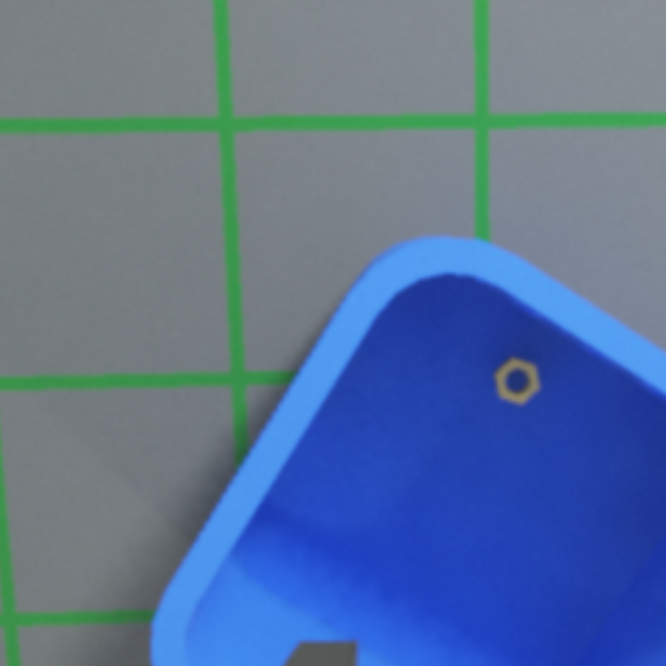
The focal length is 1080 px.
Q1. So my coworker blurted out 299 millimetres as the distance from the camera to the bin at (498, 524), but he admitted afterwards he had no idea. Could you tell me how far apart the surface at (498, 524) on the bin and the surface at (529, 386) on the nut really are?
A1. The segment joining the surface at (498, 524) on the bin and the surface at (529, 386) on the nut has a length of 36 millimetres.

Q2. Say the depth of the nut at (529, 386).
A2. The depth at the nut at (529, 386) is 254 millimetres.

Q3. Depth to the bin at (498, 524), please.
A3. The distance from the camera to the bin at (498, 524) is 262 millimetres.

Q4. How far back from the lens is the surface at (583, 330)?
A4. In camera coordinates, the surface at (583, 330) has a depth of 185 millimetres.

